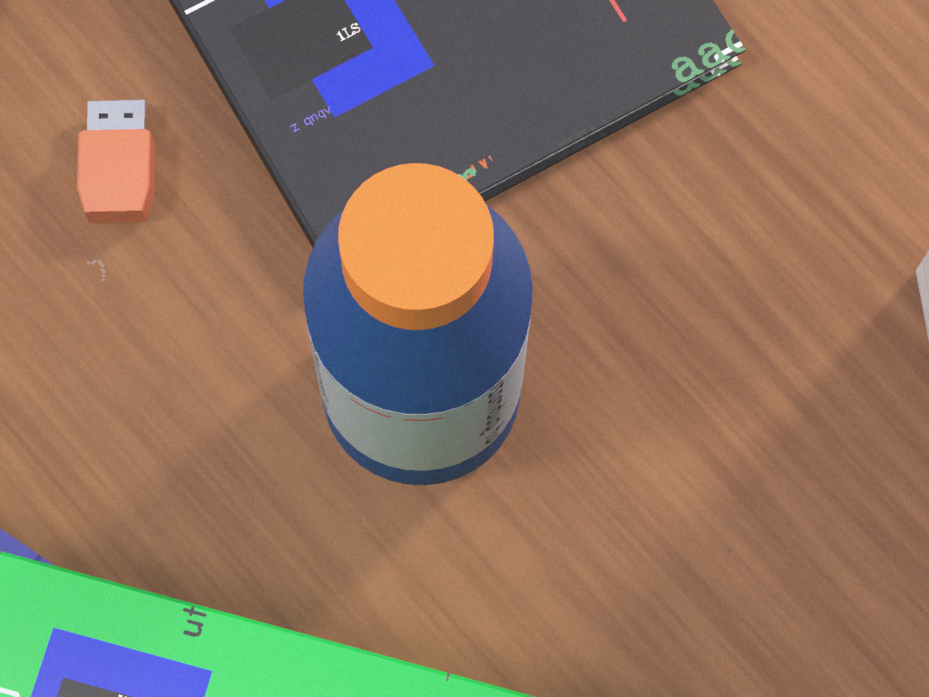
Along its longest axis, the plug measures 3.1 cm.
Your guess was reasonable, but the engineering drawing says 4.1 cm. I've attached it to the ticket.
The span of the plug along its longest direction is 4.1 cm.
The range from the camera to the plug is 70.5 cm.
